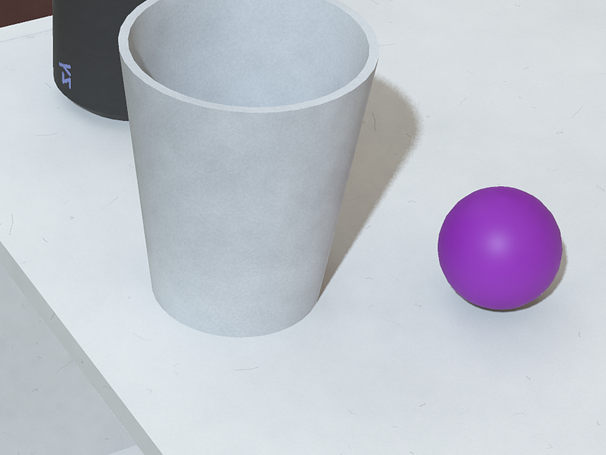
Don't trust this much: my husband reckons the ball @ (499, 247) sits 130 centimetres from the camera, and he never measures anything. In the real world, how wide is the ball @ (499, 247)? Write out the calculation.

Distance ≈ 63.4 cm
Edges: (456, 204), (544, 292)
Size in the image = √((544 − 456)² + (292 − 204)²) = 124 px
Focal length ≈ 1990 px
Real size = distance × size in the image / focal length = 63.4 × 124 / 1990 = 4.0 cm
